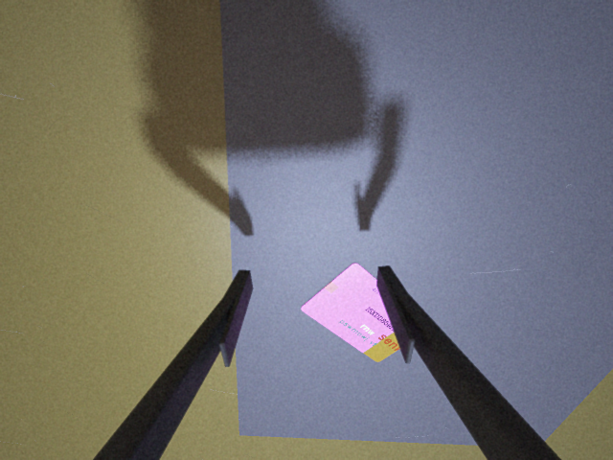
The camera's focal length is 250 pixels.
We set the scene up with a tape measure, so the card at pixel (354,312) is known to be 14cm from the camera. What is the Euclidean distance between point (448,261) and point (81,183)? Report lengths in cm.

About 17.1cm

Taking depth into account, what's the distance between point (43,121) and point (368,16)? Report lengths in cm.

About 12.6cm

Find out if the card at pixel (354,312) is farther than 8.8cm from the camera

Yes

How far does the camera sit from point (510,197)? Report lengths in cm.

About 11.2cm

